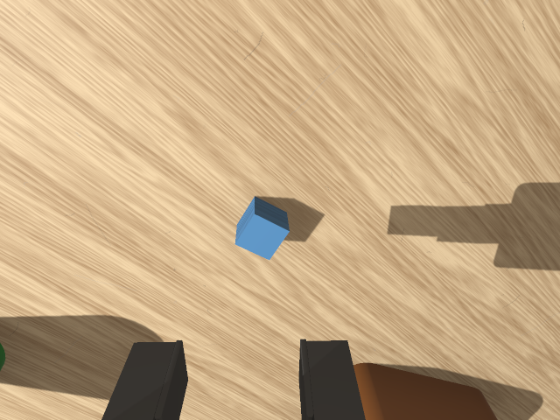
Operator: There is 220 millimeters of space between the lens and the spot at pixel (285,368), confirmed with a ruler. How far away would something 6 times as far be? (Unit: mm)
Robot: 1320
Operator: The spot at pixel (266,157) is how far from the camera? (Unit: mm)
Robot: 160
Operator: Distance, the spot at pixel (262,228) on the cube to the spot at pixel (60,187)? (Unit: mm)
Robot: 86
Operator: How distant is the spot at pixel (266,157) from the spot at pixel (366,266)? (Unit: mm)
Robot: 75
